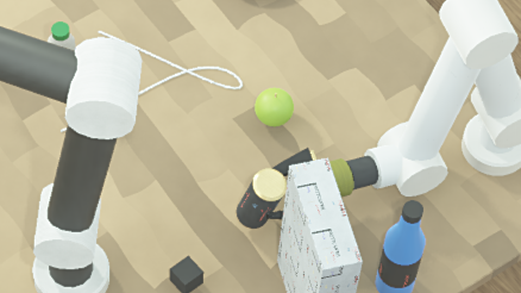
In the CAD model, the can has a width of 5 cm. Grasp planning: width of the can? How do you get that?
True size = 5.0 cm (as stated)
There's nothing to calculate: the width is 5.0 cm.
